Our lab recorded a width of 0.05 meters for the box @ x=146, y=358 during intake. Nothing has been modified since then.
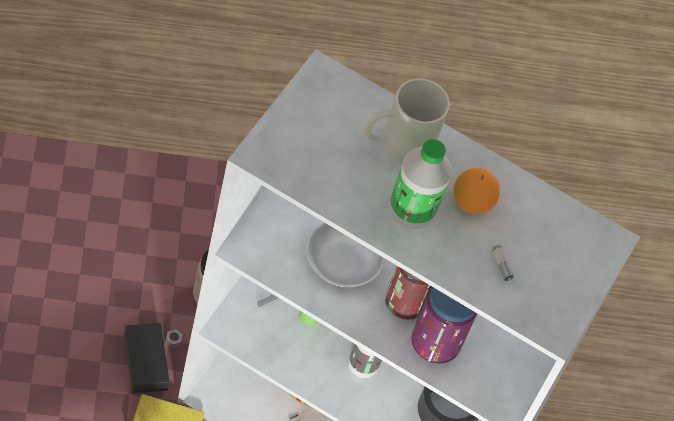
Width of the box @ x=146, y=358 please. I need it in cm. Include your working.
Real span = 5.0 cm (your figure)
So the width is 5.0 cm.
